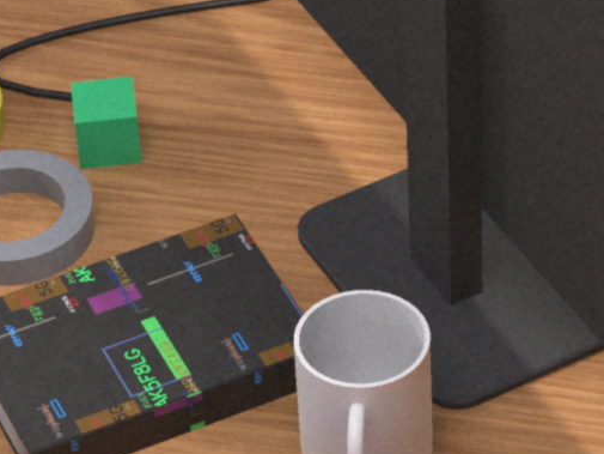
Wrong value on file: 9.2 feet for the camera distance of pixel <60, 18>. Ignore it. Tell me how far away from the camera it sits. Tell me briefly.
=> Roughly 8 feet.
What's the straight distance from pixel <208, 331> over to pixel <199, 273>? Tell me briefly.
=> Just about 0.2 feet.
